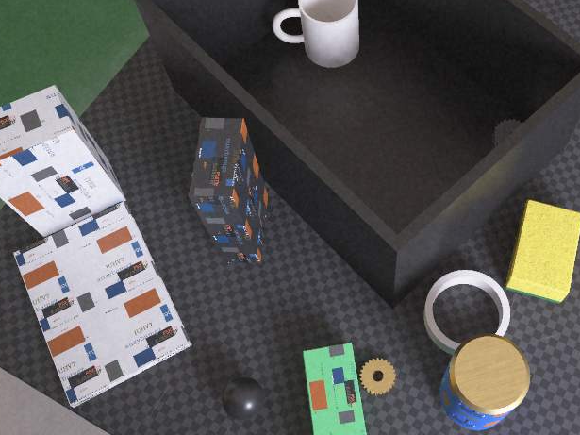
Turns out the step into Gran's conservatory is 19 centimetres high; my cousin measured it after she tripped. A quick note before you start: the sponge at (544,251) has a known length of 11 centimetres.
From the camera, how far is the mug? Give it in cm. Approximately 87.5 centimeters.
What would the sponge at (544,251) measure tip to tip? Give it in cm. 11 centimeters.
